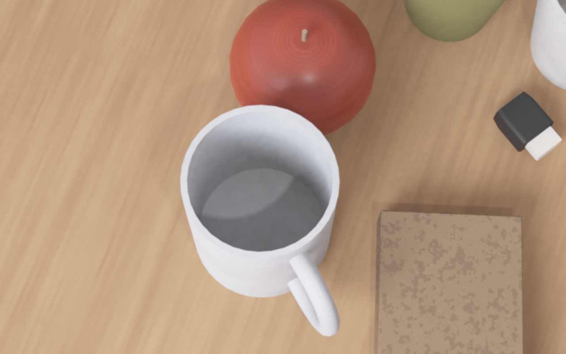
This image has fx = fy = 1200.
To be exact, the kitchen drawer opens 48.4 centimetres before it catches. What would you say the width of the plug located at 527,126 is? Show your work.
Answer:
Distance from the camera ≈ 64.7 cm
Edges: (507, 103), (548, 152)
Size in the image = √((548 − 507)² + (152 − 103)²) = 64 px
True size = distance from the camera × size in the image / focal length = 64.7 × 64 / 1200 = 3.5 cm
